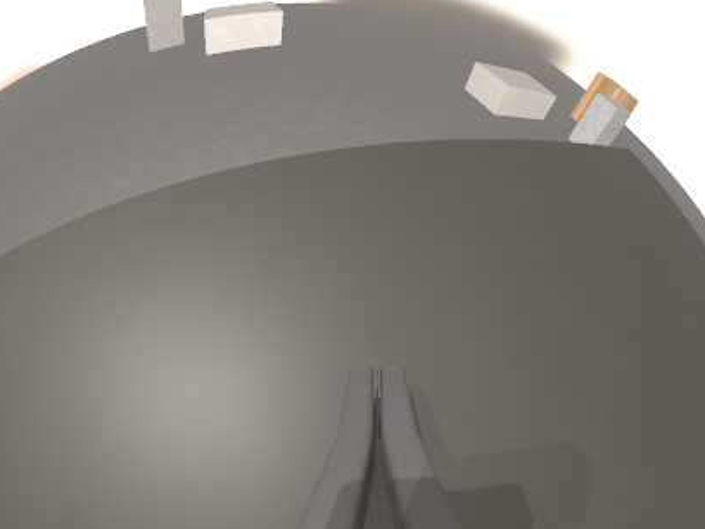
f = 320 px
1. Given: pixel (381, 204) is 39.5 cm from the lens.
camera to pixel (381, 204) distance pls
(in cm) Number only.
39.5
